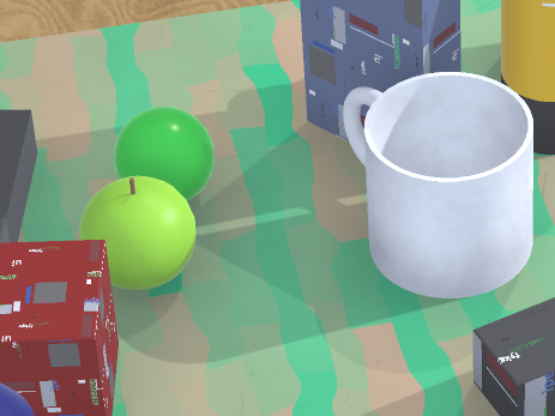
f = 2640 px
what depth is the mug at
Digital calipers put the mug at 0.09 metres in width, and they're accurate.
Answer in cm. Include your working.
Real size = 9.0 cm (as stated)
Edge pixels: (367, 201), (532, 168)
Apparent size = √((532 − 367)² + (201 − 168)²) = 168 px
Depth = focal length × real size ÷ apparent size = 2640 × 9.0 ÷ 168 = 141.4 cm
